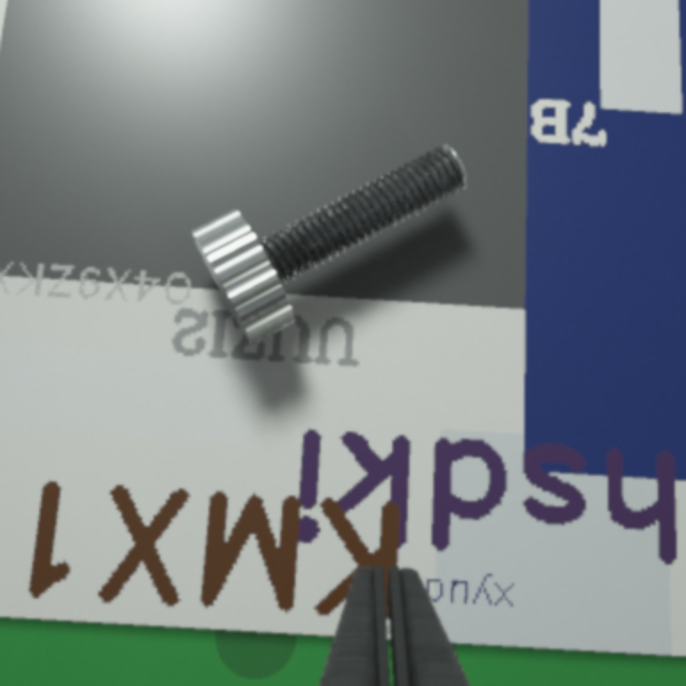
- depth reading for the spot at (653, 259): 23.7 centimetres
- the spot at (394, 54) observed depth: 24.6 centimetres
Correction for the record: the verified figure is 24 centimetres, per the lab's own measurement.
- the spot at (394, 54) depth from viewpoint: 24 centimetres
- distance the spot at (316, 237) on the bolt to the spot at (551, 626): 9.9 centimetres
